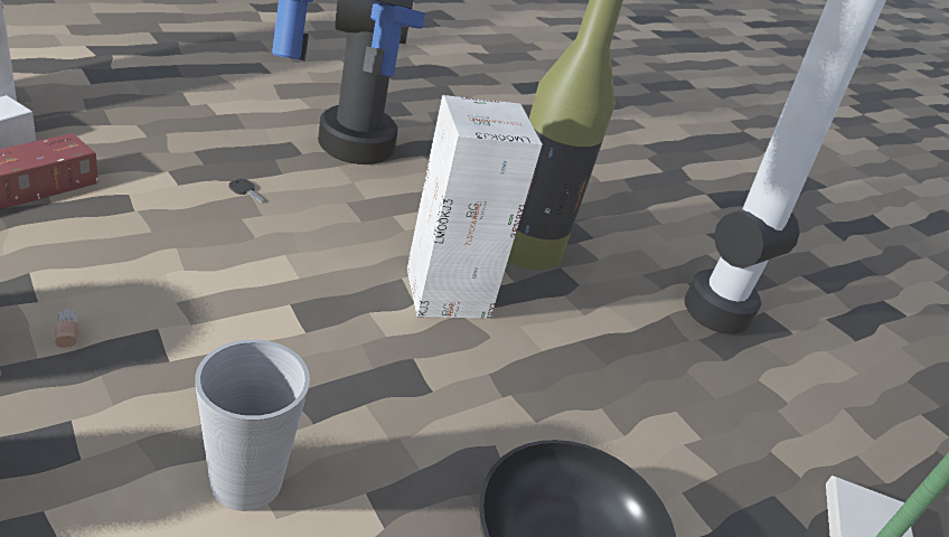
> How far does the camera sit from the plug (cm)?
61.5
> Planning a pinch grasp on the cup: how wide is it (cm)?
6.1
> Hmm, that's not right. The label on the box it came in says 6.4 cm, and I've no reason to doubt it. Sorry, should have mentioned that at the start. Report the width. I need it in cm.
6.4
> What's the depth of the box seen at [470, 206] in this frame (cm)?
69.9
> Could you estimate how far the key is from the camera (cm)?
87.3
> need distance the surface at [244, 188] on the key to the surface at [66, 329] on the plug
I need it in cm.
28
